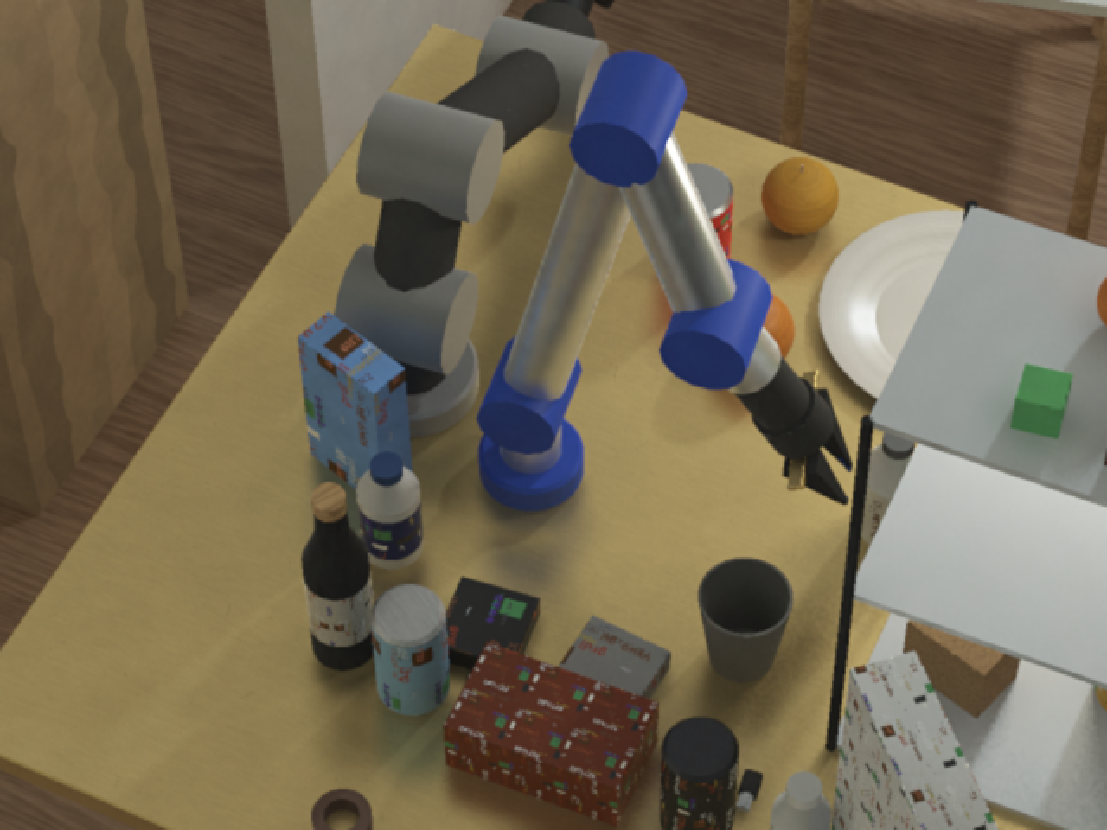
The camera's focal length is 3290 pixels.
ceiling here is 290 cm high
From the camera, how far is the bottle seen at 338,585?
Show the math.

Real size ≈ 5.6 cm
Opposite edges: (305, 580), (369, 572)
Apparent size = √((369 - 305)² + (580 - 572)²) = 64 px
Depth = focal length × real size / apparent size = 3290 × 5.6 / 64 = 287.9 cm
